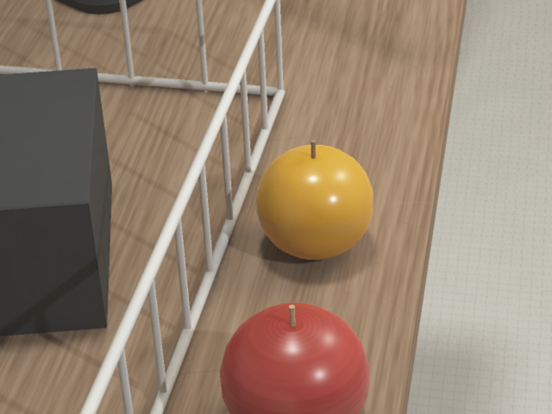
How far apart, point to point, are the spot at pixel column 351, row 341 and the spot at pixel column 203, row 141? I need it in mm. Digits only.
140
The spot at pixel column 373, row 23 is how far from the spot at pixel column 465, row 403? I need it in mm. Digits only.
768
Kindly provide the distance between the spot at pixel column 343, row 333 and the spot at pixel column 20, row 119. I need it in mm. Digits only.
215
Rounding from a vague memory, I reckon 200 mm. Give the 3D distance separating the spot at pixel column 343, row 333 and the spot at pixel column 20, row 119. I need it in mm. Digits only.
215
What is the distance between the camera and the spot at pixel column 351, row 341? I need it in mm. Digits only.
596
